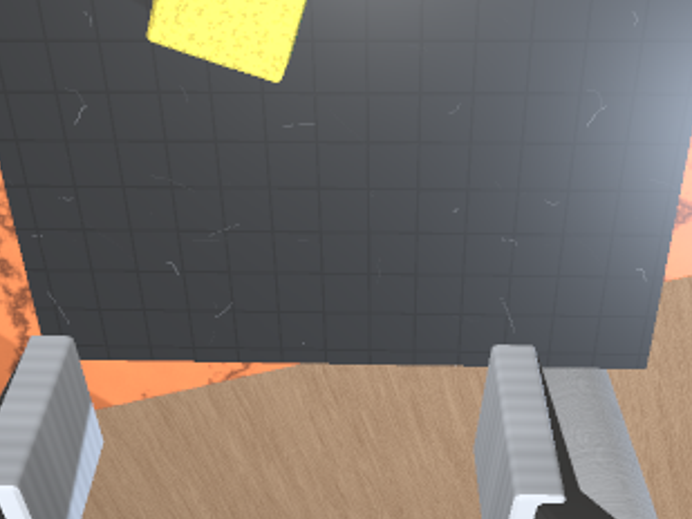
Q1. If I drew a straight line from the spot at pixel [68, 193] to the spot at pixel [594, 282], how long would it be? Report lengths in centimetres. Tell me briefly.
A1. Estimated: 28.9 cm.

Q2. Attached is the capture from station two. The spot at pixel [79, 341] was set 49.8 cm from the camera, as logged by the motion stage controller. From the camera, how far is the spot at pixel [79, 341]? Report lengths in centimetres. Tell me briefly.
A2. 49.8 cm, as you mentioned.

